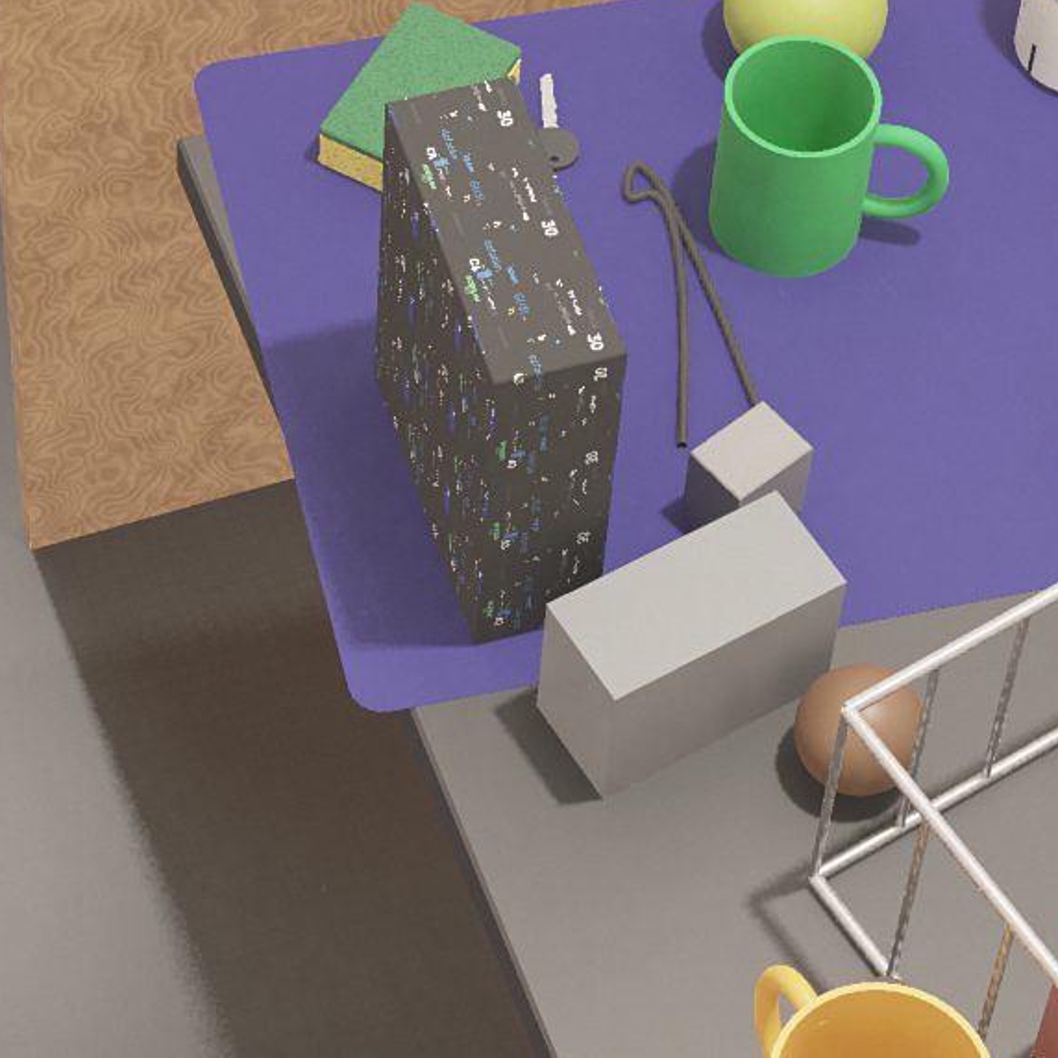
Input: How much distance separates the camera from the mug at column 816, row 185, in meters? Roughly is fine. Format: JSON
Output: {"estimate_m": 2.1}
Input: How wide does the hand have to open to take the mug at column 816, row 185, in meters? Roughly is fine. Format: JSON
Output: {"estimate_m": 0.1}
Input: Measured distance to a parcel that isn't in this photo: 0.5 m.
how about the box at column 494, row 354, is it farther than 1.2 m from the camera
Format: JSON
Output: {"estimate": true}
